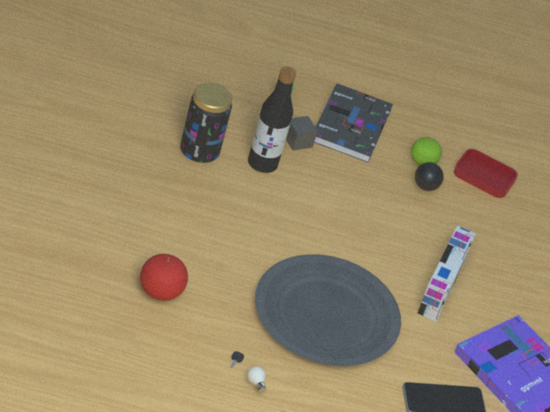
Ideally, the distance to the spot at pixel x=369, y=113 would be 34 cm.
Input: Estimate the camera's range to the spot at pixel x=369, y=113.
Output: 376 cm
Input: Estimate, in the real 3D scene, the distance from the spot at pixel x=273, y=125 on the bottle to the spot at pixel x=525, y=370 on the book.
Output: 65 cm
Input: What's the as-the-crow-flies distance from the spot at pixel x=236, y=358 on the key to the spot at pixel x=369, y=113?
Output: 74 cm
